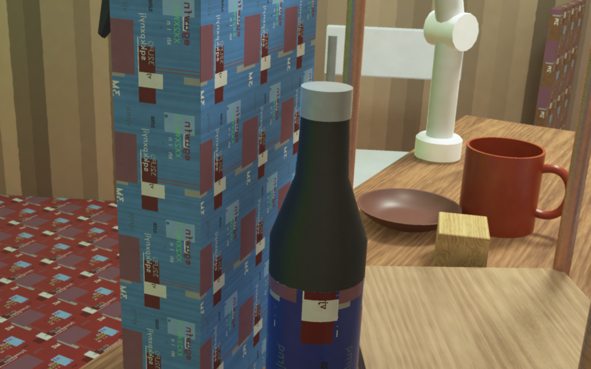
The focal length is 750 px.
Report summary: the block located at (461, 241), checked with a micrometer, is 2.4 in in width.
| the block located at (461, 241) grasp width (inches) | 2.4 |
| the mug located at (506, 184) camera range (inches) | 38.9 |
